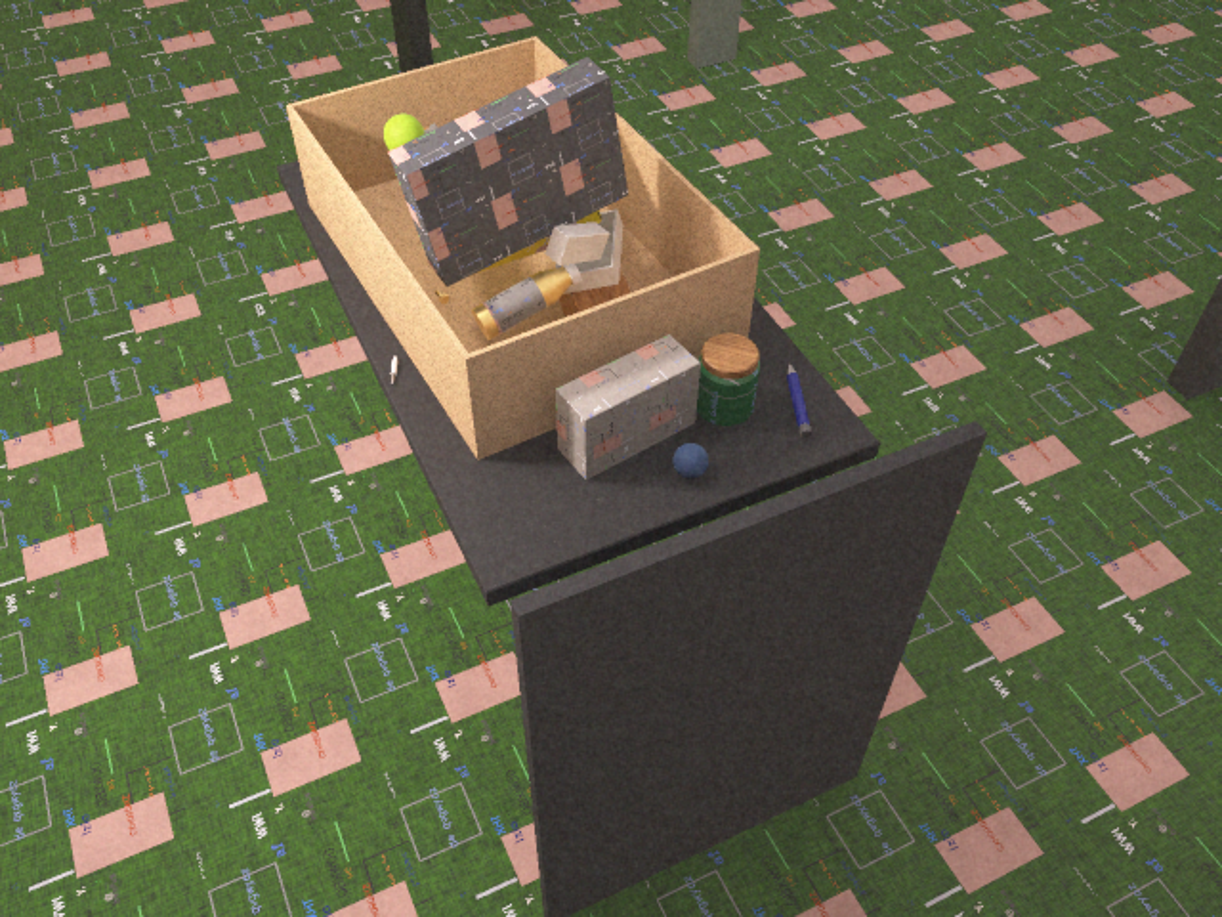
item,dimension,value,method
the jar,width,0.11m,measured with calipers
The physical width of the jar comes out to 0.11m.
